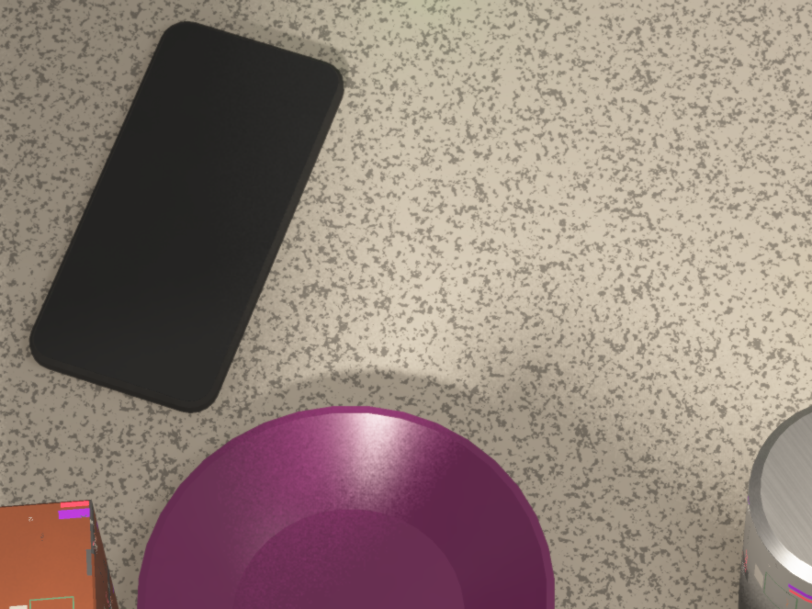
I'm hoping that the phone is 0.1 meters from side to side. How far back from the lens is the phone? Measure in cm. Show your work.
Actual span ≈ 7.7 cm
Endpoints: (98, 178), (277, 253)
Span in the image = √((277 − 98)² + (253 − 178)²) = 194 px
Focal length ≈ 4330 px
Distance = focal length × actual span / span in the image = 4330 × 7.7 / 194 = 171.9 cm
